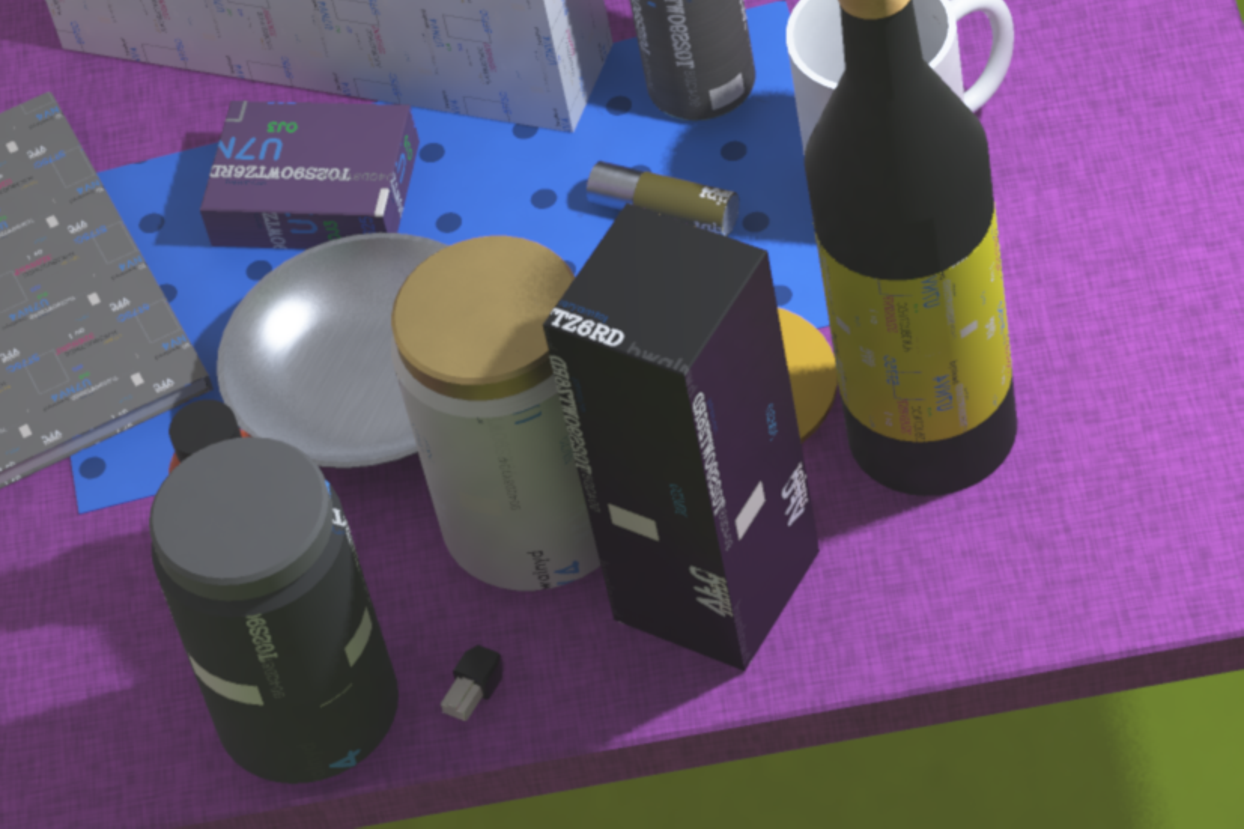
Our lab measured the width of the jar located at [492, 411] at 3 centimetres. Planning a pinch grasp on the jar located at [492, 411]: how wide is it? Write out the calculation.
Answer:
Real size ≈ 3.0 cm (given)
No estimate is needed, so the answer is 3.0 cm.
